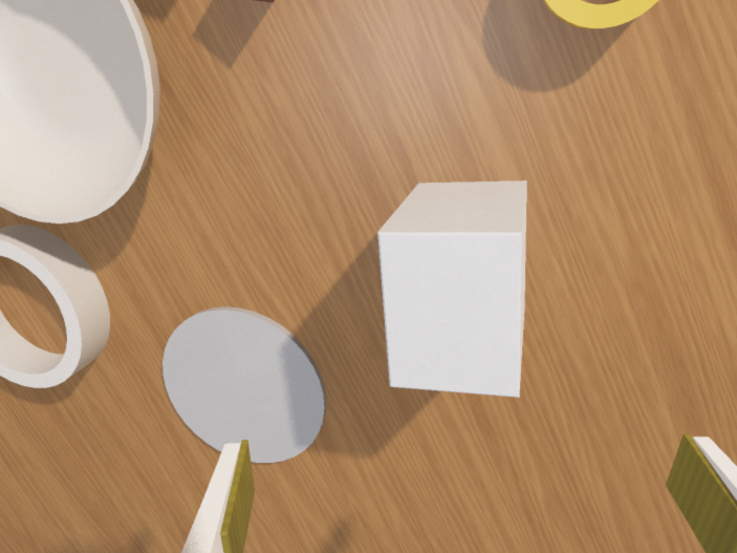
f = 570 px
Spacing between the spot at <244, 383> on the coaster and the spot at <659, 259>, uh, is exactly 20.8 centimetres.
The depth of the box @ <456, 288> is 18.1 centimetres.
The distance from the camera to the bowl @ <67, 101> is 27.1 centimetres.
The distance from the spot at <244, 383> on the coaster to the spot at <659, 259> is 20.8 centimetres.
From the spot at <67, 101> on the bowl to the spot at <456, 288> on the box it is 21.2 centimetres.
